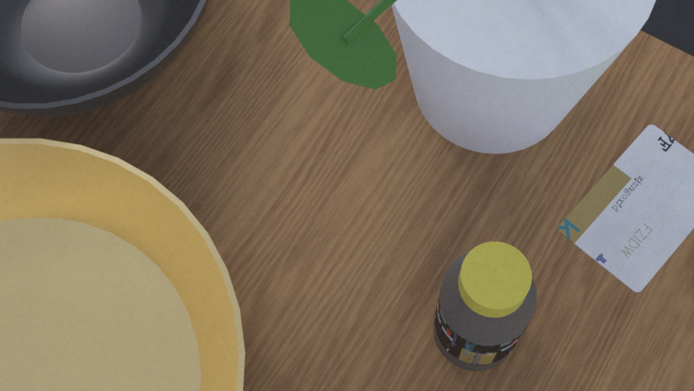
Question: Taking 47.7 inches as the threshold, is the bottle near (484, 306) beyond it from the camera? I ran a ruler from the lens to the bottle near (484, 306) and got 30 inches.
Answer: no

